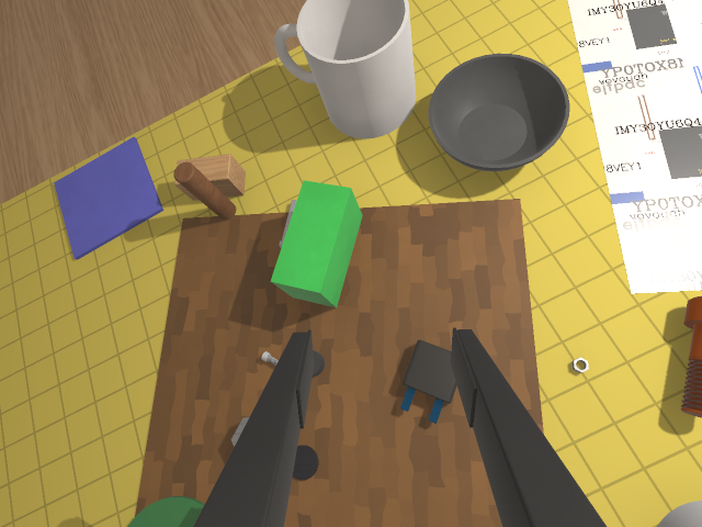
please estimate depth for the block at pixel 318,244 around 32.9 centimeters
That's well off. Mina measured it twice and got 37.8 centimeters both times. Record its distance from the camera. 37.8 centimeters
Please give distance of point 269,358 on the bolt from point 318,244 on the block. around 12.4 centimeters
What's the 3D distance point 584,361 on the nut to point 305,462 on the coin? around 25.5 centimeters
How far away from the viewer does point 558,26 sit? around 47.1 centimeters
